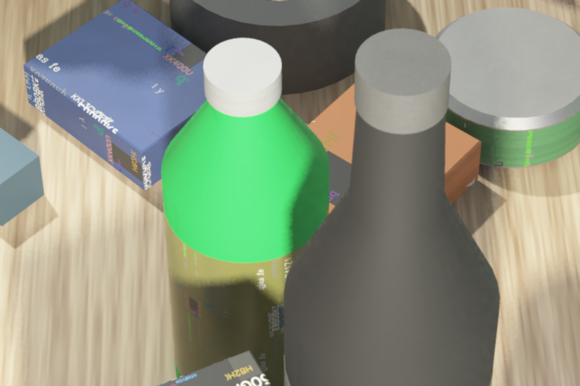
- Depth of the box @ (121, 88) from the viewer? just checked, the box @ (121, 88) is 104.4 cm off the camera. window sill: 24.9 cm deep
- 104.4 cm from the camera.
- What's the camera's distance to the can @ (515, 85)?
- 103.5 cm from the camera.
